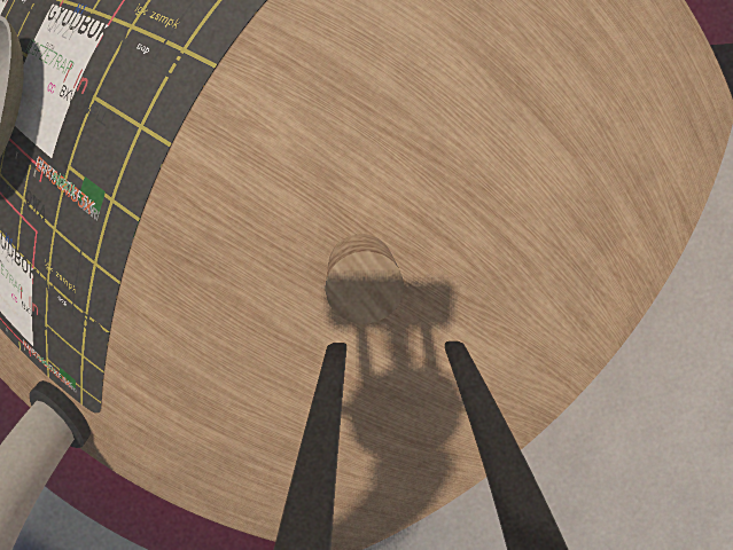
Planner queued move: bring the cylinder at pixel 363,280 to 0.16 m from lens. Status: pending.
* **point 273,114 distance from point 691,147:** 0.357 m
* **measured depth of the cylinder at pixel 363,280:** 0.148 m
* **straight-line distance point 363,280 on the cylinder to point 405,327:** 0.065 m
